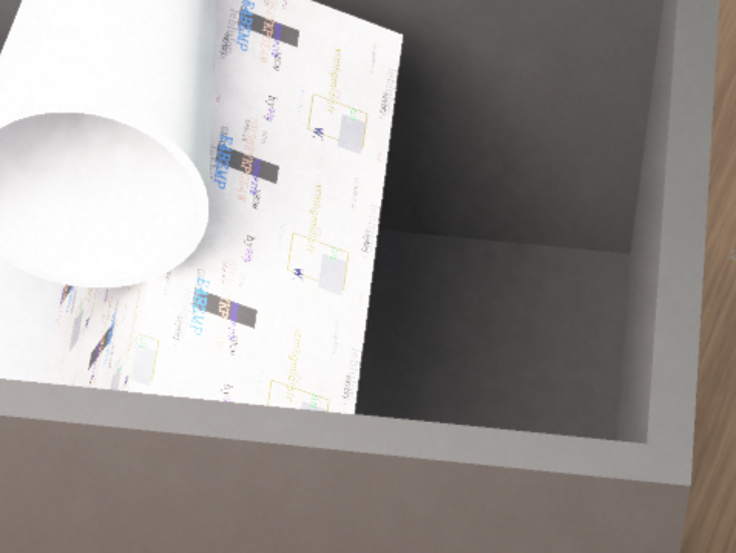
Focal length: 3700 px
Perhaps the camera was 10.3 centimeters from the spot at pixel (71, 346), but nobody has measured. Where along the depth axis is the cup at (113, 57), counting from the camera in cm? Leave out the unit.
101.5
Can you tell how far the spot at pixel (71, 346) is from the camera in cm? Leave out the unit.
110.6
